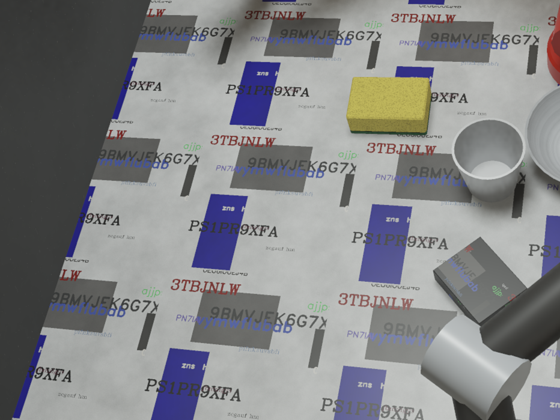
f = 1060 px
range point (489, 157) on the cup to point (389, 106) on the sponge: 0.15 meters
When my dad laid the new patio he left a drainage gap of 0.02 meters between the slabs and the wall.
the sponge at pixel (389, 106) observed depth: 1.39 meters
